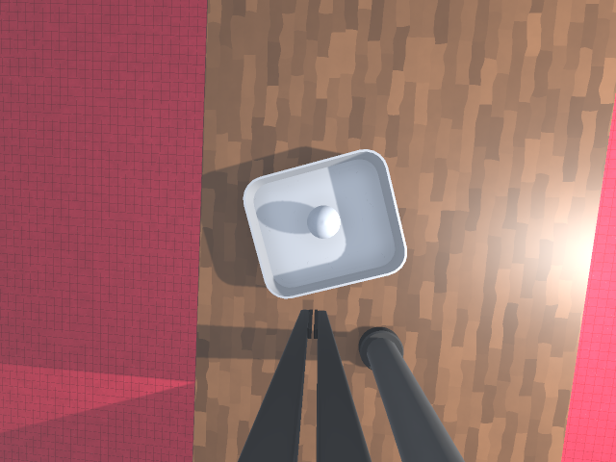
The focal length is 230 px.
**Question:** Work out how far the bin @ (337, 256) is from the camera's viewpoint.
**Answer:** It's roughly 0.48 m from the lens.

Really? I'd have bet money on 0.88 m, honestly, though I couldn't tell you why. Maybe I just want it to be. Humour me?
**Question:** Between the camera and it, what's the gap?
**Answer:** Roughly 0.48 m from the viewpoint.

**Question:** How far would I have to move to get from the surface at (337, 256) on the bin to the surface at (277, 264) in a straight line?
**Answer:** My estimate is 0.127 m.

